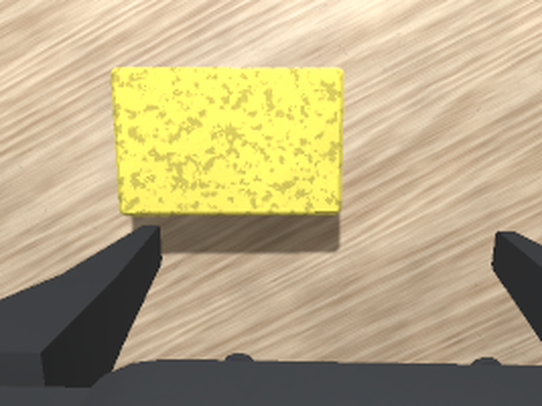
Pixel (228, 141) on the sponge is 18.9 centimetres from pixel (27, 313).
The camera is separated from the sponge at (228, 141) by 29.7 centimetres.
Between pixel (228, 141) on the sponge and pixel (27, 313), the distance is 18.9 centimetres.
